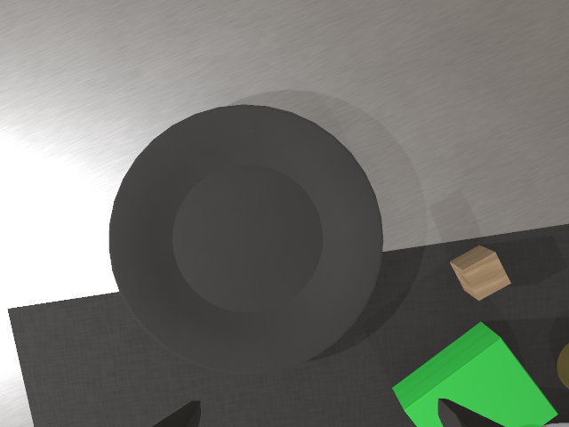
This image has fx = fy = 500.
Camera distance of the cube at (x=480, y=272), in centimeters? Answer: 42.5
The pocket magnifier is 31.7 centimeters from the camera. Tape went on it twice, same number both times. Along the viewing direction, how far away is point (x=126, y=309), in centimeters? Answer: 45
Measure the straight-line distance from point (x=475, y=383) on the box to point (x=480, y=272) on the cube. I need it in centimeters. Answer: 9.5
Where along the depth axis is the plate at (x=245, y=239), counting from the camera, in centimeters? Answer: 44.1
